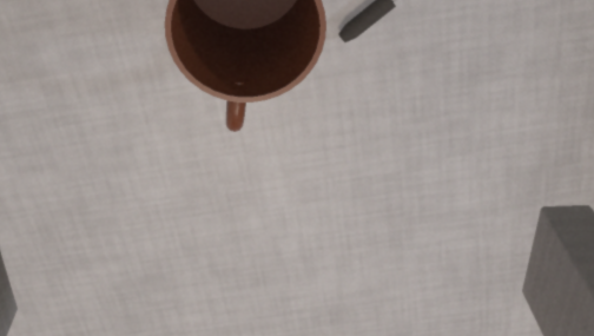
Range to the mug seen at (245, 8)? about 42 centimeters
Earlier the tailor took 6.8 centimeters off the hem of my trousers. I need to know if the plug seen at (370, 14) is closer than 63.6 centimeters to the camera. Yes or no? yes
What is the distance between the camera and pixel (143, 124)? about 46.4 centimeters
